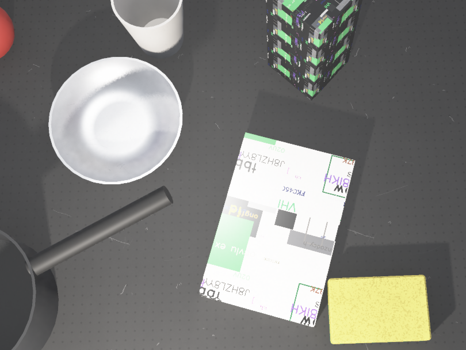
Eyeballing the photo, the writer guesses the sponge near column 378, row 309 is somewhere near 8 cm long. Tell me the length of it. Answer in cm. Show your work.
Depth ≈ 84.1 cm
Opposite edges: (328, 311), (428, 307)
Size in pixels = √((428 − 328)² + (311 − 307)²) = 100 px
Focal length ≈ 750 px
Actual size = depth × size in pixels / focal length = 84.1 × 100 / 750 = 11.2 cm
